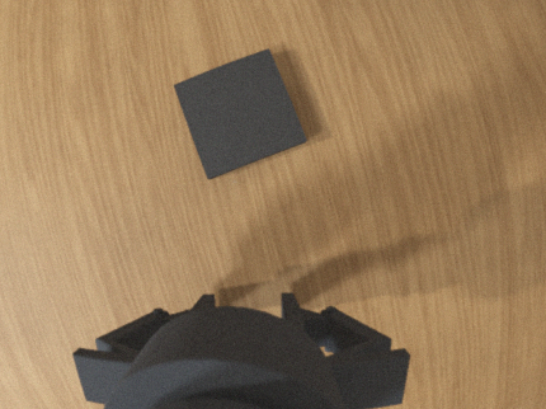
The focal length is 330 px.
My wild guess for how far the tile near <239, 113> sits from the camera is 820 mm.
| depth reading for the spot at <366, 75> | 165 mm |
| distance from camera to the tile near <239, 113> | 156 mm |
